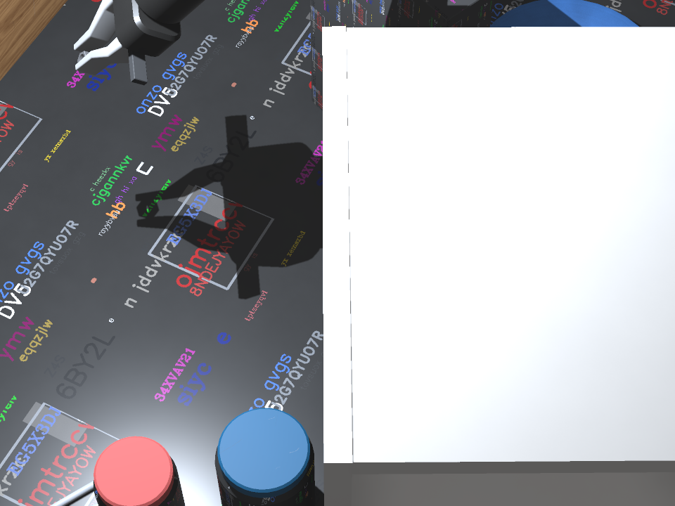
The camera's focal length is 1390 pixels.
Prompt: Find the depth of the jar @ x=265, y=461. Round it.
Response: 45 inches

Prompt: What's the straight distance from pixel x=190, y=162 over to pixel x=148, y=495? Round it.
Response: 18 inches

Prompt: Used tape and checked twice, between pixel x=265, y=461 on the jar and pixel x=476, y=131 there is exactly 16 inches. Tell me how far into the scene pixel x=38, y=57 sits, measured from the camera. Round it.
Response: 62 inches

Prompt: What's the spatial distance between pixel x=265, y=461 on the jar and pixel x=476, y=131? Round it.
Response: 16 inches

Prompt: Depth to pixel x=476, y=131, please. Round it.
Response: 35 inches

